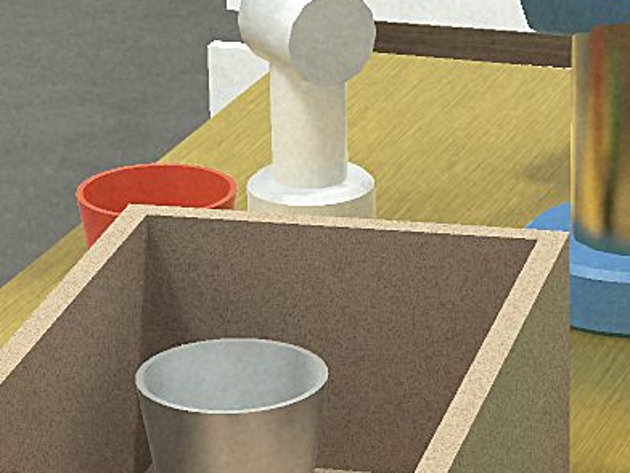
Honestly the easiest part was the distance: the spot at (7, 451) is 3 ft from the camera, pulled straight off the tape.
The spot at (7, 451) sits 3 ft from the camera.
